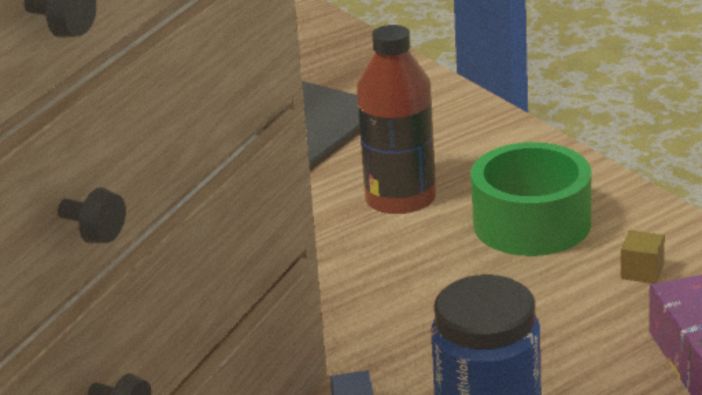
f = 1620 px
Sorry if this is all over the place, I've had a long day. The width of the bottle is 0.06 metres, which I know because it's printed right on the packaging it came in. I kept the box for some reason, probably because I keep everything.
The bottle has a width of 0.06 metres.
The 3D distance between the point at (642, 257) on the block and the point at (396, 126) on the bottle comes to 0.23 metres.
